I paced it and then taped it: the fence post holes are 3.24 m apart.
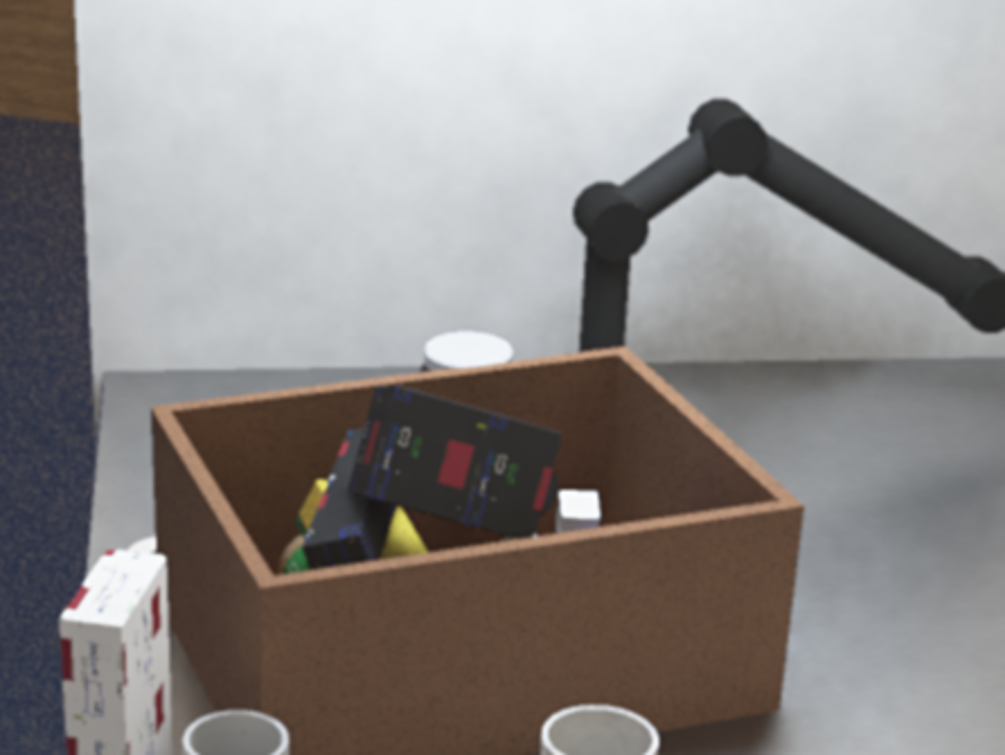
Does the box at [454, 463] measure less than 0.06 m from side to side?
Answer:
no
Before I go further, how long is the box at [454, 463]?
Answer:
0.13 m
